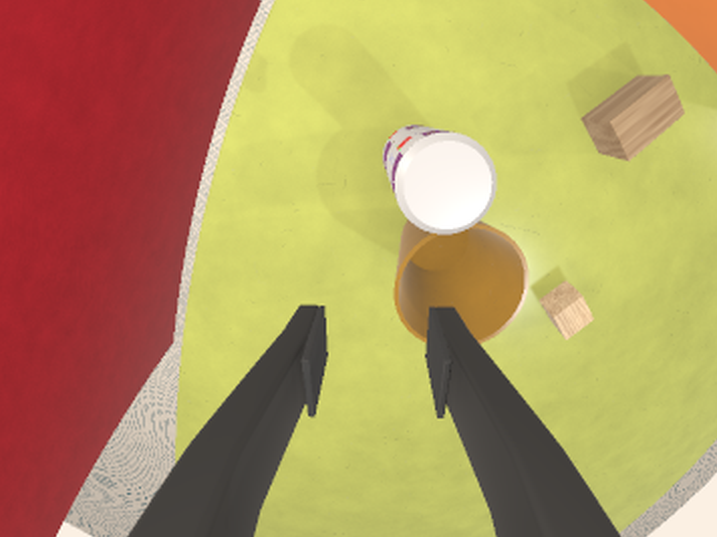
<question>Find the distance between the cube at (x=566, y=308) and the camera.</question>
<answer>31.5 centimetres</answer>
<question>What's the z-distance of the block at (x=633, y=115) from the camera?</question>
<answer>22.9 centimetres</answer>
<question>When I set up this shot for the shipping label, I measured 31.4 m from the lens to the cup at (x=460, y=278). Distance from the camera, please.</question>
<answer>It looks closer to 31.4 centimetres, so I'd double-check that 31.4 m.</answer>
